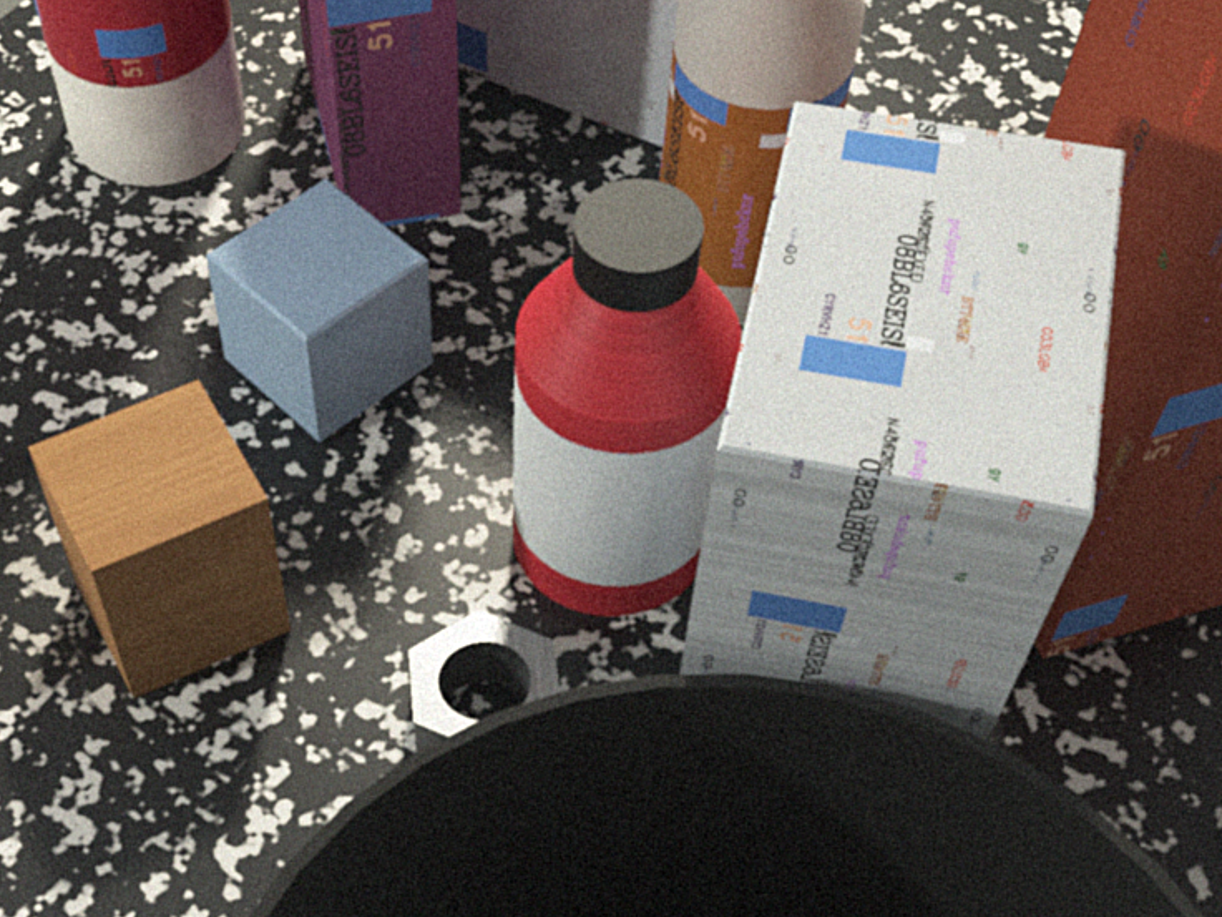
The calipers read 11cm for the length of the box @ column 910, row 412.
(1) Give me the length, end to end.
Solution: 11cm
